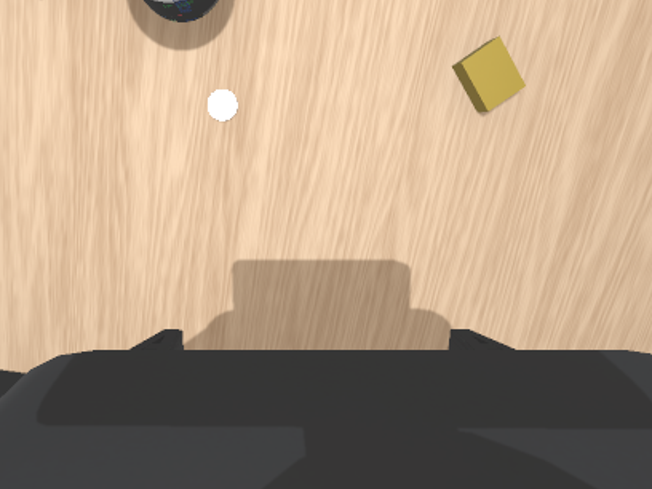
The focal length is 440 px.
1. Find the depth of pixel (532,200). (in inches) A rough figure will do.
roughly 13 inches
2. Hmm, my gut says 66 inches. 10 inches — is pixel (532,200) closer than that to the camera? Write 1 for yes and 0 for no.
0
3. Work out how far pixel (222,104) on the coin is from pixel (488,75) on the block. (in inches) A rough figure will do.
roughly 6 inches
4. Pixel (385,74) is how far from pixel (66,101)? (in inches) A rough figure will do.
roughly 8 inches
